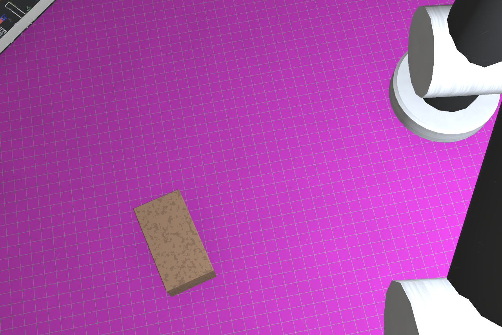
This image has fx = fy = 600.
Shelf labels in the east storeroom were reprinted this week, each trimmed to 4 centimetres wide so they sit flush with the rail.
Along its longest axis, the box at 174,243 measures 11 centimetres.
